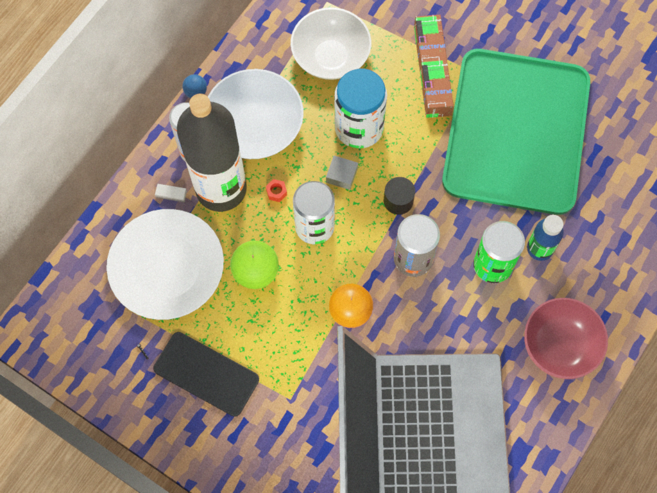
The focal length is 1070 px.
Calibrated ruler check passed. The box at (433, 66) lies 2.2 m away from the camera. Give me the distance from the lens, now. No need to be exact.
2.2 m.
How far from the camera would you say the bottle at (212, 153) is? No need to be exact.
1.9 m.
